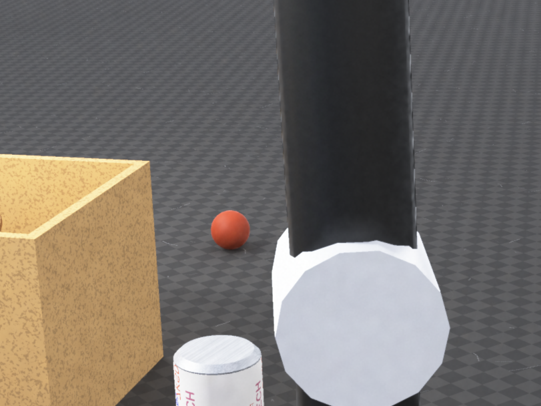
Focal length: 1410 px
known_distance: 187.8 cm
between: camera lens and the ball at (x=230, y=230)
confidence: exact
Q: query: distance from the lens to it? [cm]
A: 187.8 cm
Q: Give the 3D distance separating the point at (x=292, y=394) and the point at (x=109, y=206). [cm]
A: around 27.2 cm
